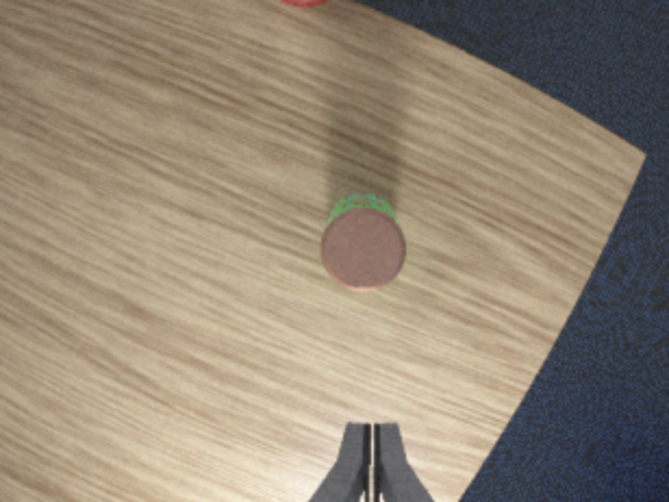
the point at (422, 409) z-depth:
0.55 m
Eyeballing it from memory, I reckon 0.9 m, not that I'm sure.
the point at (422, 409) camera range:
0.55 m
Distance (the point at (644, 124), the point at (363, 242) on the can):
1.09 m
